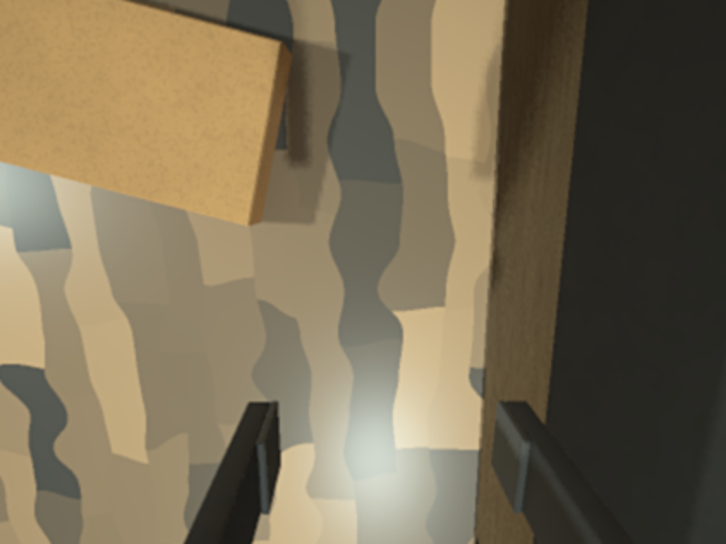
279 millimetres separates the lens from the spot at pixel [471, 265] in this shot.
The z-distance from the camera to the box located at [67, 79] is 241 millimetres.
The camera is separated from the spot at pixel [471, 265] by 279 millimetres.
